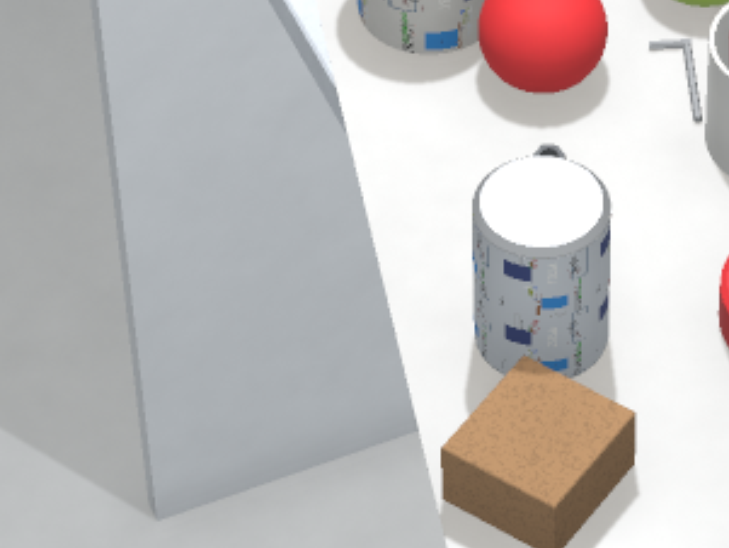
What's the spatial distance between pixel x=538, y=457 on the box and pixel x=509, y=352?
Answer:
~0.3 feet
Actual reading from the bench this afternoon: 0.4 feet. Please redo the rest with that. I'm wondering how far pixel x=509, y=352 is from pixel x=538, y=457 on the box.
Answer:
0.4 feet
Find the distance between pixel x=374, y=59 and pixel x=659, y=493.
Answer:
~1.6 feet
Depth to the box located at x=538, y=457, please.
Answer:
~9.1 feet
